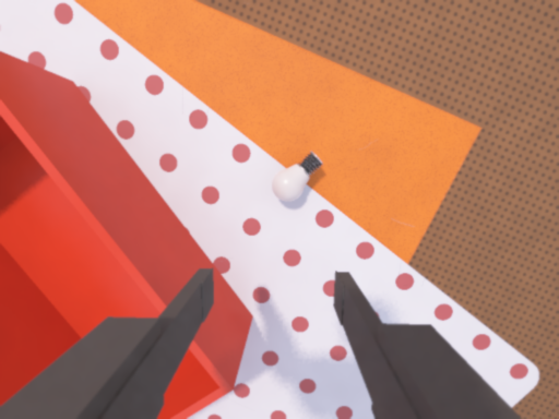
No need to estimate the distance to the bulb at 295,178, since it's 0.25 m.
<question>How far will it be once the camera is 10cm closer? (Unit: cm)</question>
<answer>That would be 15cm.</answer>
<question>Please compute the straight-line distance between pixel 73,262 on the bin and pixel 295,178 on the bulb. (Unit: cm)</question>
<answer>I get 27.6cm.</answer>
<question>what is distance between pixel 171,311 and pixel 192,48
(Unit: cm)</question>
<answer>It comes to 26cm.</answer>
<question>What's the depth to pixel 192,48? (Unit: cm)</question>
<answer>Depth: 26.7cm.</answer>
